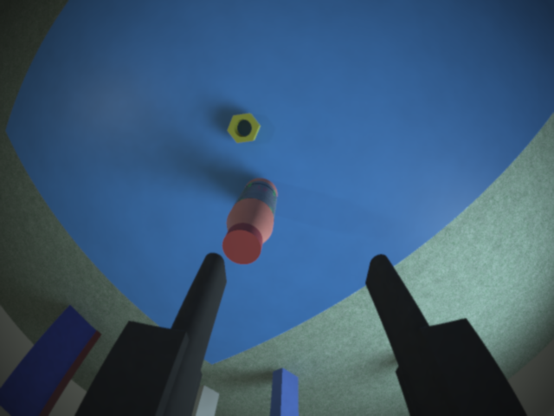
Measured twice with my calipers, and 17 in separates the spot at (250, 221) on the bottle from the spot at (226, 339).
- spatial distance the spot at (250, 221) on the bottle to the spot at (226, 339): 17 in.
